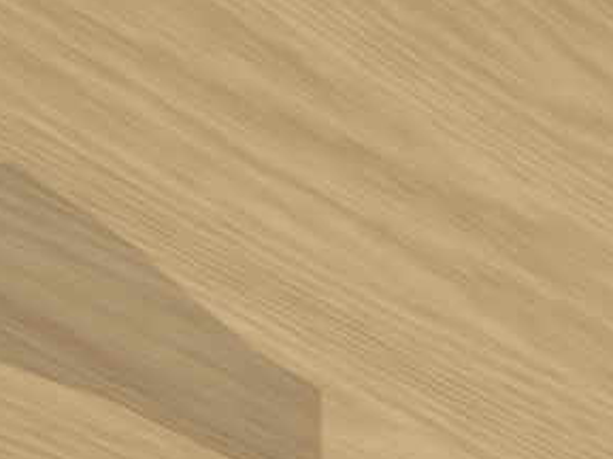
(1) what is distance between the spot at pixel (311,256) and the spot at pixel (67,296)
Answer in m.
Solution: 0.049 metres.
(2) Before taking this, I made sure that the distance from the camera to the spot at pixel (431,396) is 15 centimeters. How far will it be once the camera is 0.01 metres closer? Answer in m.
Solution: 0.14 metres.
